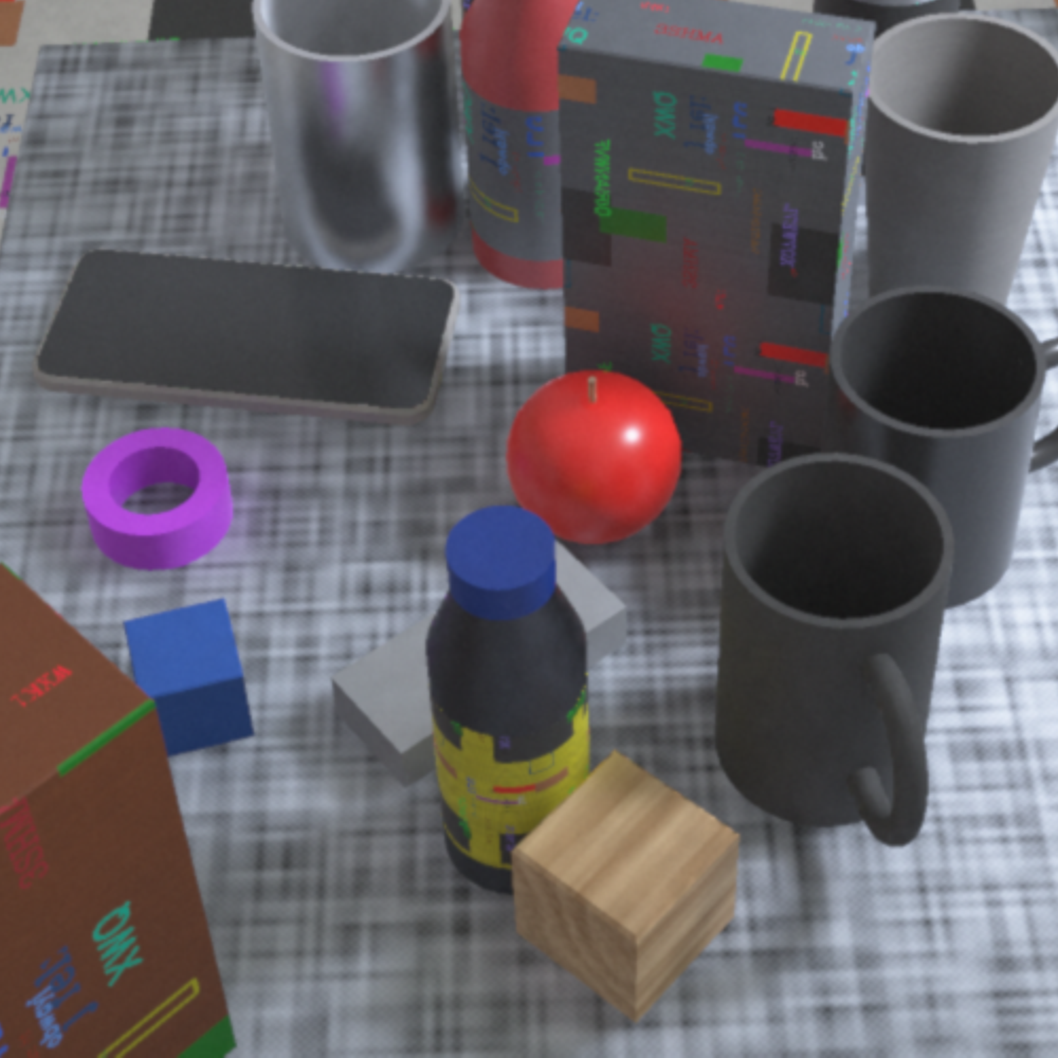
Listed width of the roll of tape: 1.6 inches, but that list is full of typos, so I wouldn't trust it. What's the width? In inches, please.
1.9
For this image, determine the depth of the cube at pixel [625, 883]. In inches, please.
26.1
